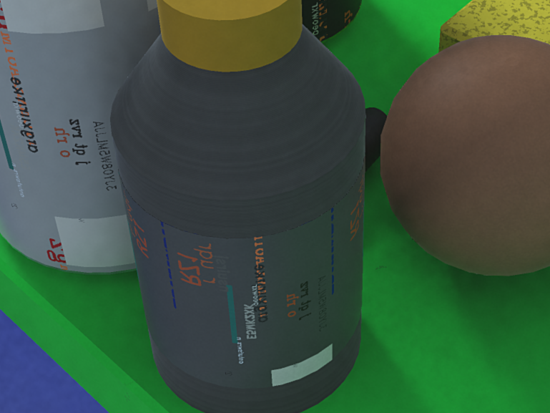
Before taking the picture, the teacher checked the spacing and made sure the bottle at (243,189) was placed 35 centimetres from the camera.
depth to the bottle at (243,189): 35 centimetres.
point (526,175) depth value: 41.1 centimetres.
